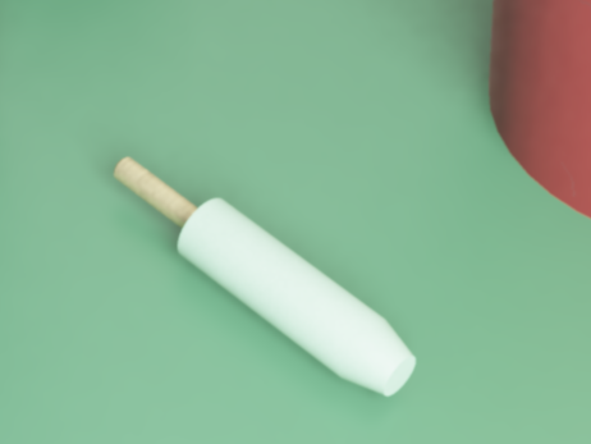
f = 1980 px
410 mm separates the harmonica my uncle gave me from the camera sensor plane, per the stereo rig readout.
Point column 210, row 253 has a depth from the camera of 297 mm.
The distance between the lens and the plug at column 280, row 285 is 291 mm.
